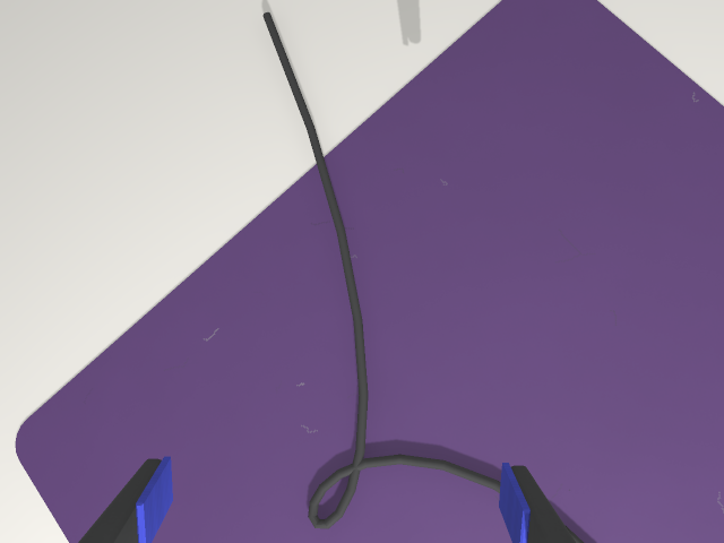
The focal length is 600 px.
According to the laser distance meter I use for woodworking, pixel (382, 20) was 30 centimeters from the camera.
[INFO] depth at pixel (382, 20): 30 centimeters.
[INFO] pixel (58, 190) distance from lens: 31.5 centimeters.
